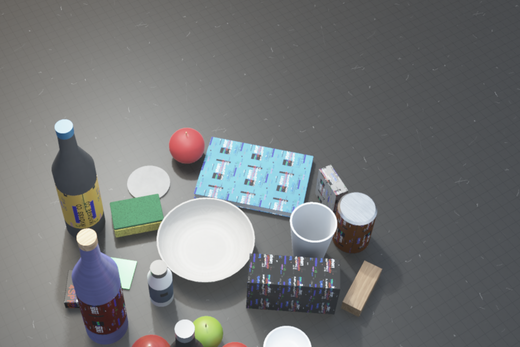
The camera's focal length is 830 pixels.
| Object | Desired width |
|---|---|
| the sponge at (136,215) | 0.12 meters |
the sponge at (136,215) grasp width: 0.1 meters
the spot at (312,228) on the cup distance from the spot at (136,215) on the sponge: 0.34 meters
